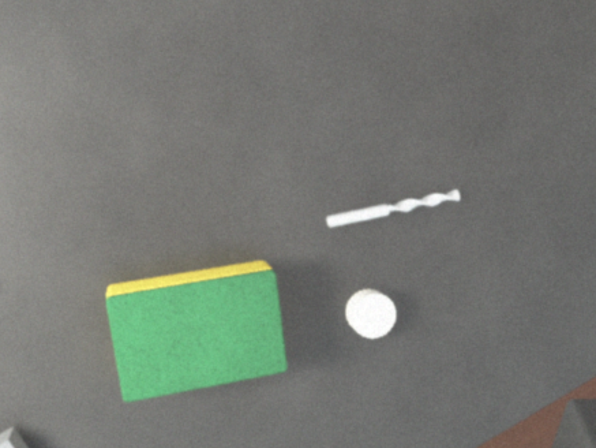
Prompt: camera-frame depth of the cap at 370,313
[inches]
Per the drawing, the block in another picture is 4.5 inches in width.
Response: 18.2 inches

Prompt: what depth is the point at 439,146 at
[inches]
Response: 18.6 inches

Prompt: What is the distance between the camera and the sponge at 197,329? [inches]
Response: 16.4 inches

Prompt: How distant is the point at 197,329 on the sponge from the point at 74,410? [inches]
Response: 4.1 inches

